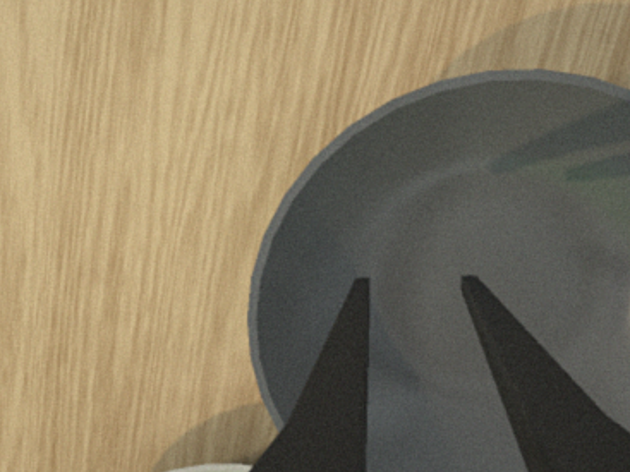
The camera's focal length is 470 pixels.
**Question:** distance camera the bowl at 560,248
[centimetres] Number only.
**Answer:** 16.9

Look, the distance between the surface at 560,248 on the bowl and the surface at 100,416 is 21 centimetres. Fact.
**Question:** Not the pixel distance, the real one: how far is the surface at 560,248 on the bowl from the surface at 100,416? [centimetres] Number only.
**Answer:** 21

